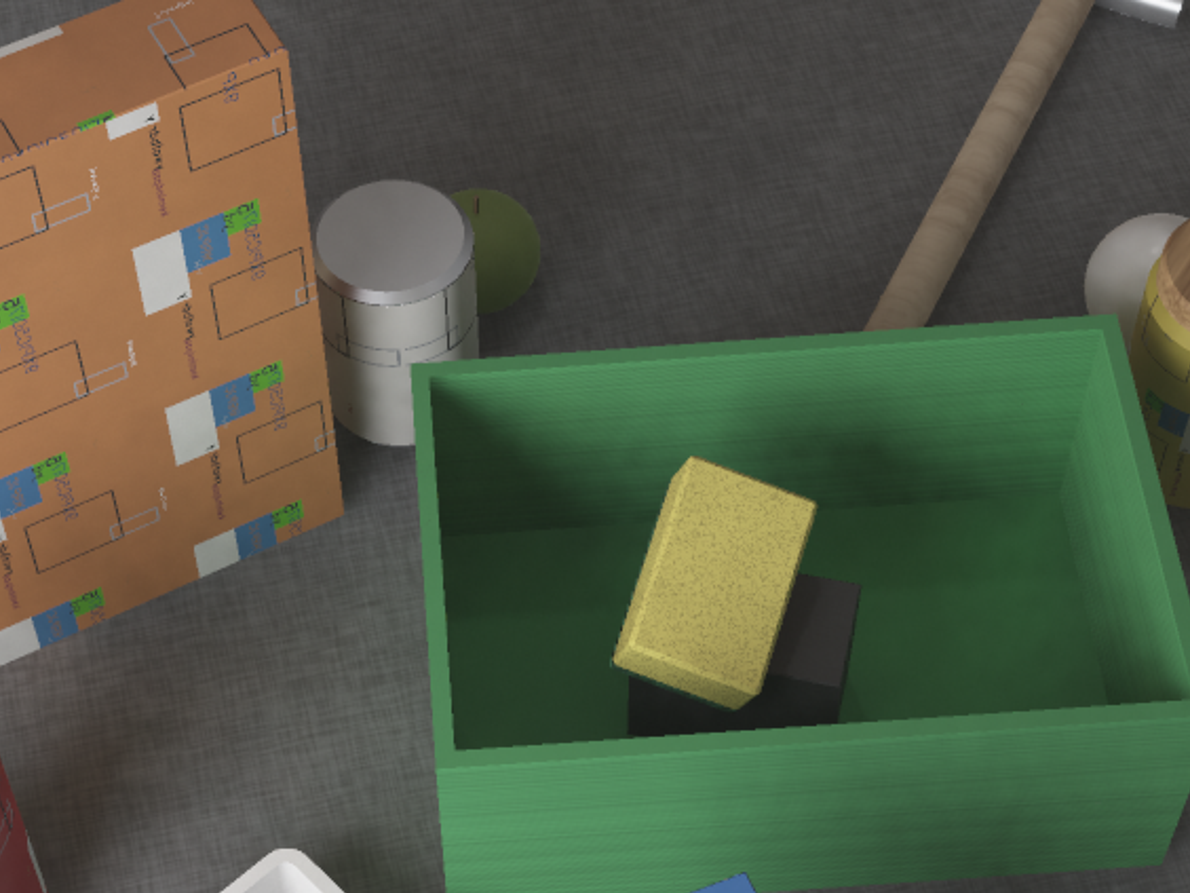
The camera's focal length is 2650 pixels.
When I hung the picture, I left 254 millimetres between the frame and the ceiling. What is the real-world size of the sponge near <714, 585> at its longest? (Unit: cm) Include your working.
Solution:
Distance ≈ 108.2 cm
Endpoints: (679, 693), (749, 477)
Size in pixels = √((749 - 679)² + (693 - 477)²) = 227 px
Actual size = distance × size in pixels / focal length = 108.2 × 227 / 2650 = 9.3 cm
